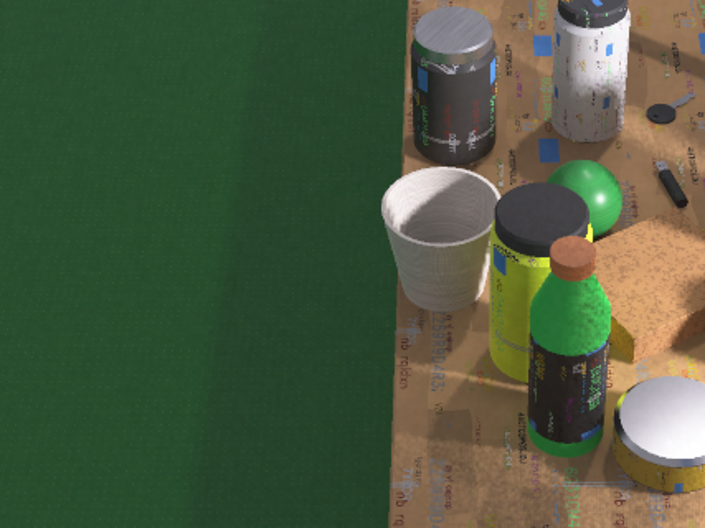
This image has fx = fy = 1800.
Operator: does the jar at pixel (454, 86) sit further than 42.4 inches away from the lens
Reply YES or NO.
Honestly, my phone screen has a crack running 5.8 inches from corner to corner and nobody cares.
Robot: YES
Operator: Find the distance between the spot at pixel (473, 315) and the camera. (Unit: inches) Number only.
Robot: 54.1
